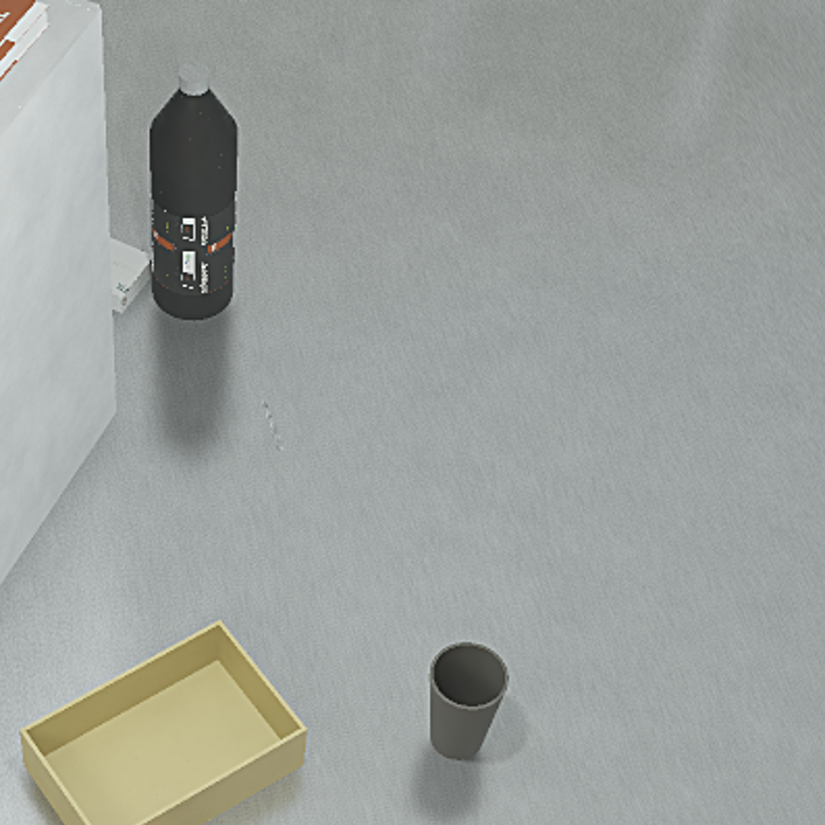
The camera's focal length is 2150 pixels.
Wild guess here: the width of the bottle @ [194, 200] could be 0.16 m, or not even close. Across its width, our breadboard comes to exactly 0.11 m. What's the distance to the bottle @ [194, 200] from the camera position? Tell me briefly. The camera is 2.14 m from the bottle @ [194, 200].
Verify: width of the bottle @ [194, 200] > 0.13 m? No
